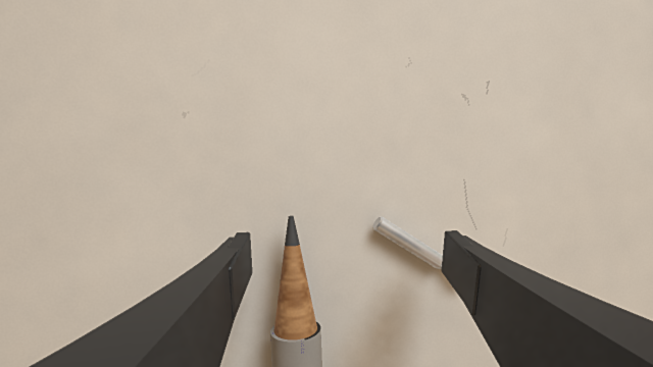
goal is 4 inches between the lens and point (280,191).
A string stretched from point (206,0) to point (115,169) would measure 3 inches.
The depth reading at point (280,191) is 5 inches.
